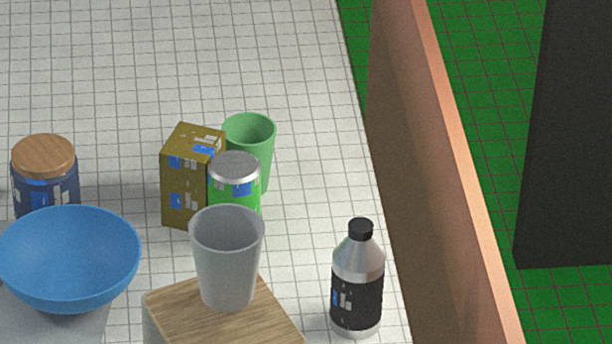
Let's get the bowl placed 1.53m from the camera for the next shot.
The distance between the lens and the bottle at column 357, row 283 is 2.09m.
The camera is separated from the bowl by 2.25m.
